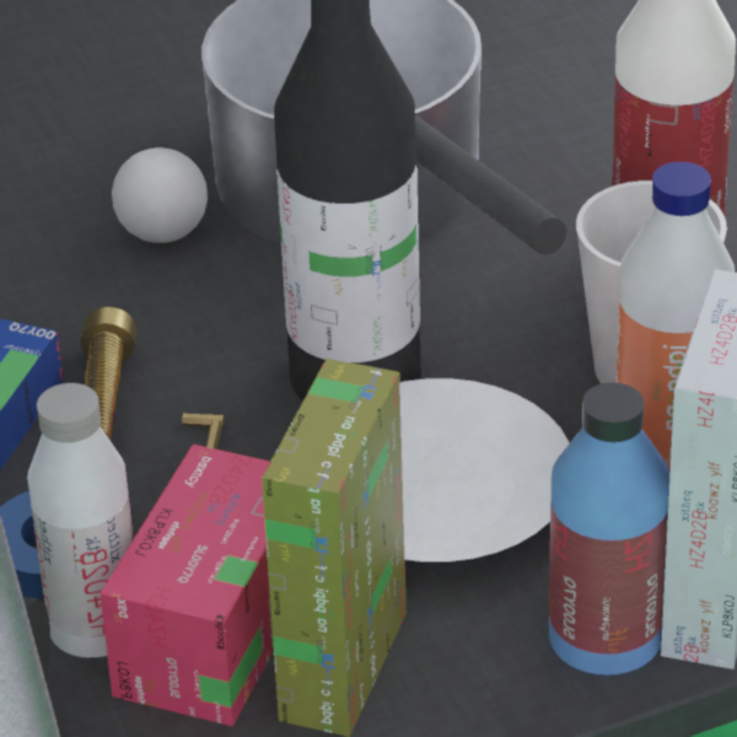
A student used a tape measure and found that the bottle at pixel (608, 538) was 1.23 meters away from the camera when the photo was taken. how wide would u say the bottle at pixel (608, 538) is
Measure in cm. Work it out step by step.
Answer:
Distance ≈ 123.0 cm (from the question)
Endpoints: (550, 525), (666, 531)
Size in pixels = √((666 − 550)² + (531 − 525)²) = 116 px
Focal length ≈ 2900 px
Physical size = distance × size in pixels ÷ focal length = 123.0 × 116 ÷ 2900 = 4.9 cm
